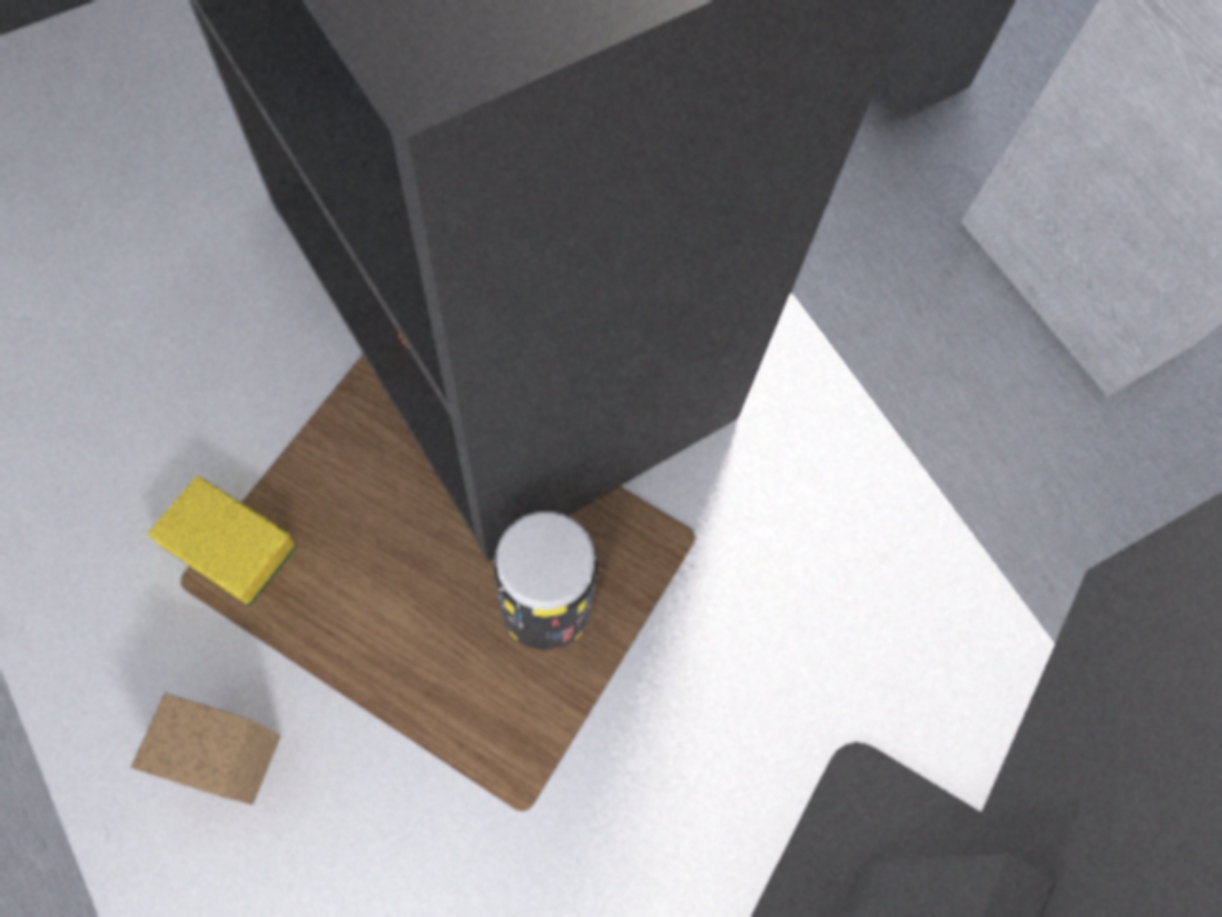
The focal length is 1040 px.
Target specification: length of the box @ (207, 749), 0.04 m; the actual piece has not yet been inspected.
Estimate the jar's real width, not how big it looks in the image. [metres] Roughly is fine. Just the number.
0.07
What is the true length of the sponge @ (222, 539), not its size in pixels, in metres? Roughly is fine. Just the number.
0.1
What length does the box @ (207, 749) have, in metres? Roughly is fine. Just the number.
0.09
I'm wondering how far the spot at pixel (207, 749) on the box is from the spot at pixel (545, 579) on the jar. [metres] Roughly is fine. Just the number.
0.26
